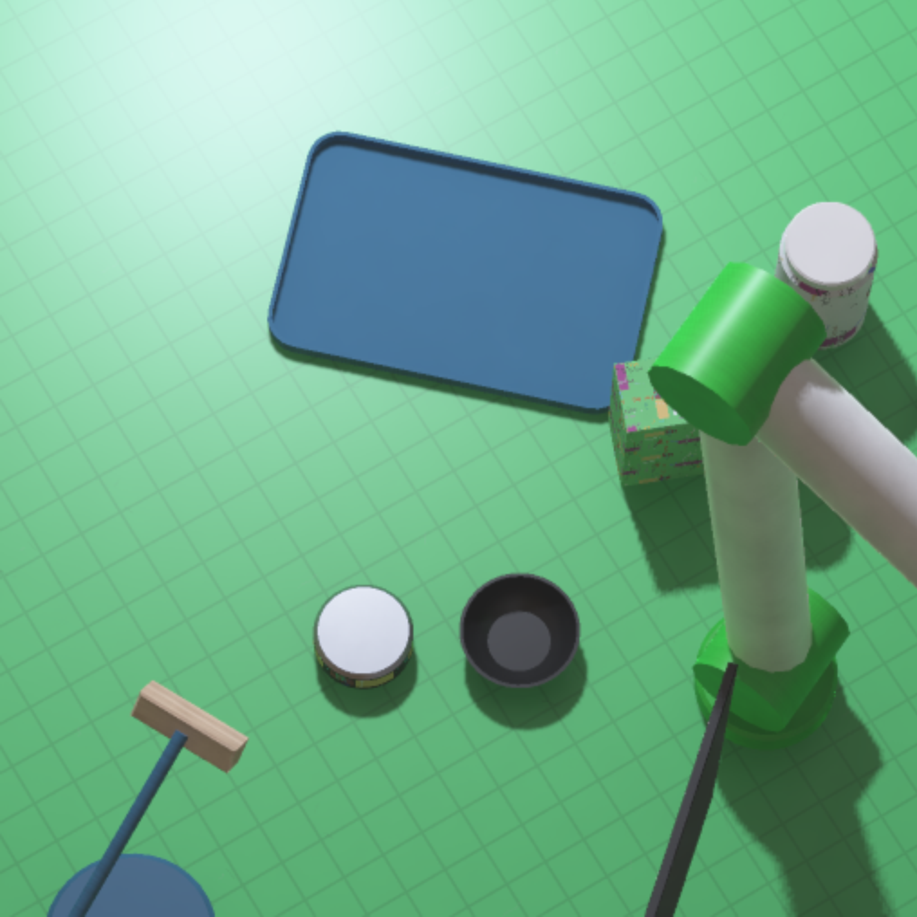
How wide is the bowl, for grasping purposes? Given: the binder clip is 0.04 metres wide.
Roughly 0.1 metres.
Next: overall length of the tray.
Roughly 0.32 metres.
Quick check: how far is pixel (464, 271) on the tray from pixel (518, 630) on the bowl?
Roughly 0.34 metres.
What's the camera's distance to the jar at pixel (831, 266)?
Roughly 4.43 metres.
